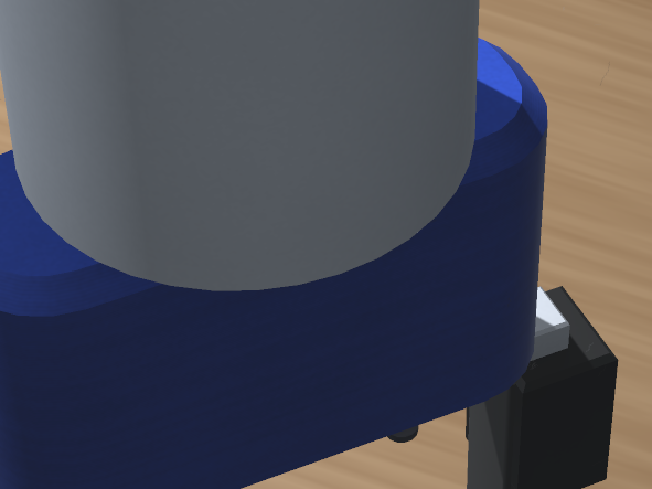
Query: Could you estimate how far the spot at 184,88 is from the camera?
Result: 252 millimeters.
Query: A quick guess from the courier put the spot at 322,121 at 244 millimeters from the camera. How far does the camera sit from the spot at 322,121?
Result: 258 millimeters.
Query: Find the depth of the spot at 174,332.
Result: 291 millimeters.
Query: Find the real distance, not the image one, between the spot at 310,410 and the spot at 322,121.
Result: 66 millimeters.
